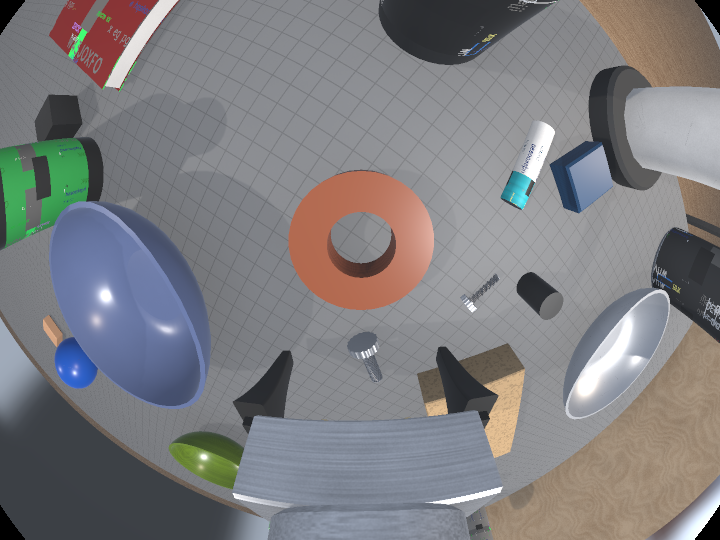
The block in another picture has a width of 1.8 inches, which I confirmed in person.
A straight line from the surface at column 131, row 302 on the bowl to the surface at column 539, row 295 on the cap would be 11 inches long.
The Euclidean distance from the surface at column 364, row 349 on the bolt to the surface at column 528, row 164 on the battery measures 5.3 inches.
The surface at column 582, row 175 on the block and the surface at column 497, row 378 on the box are 5.3 inches apart.
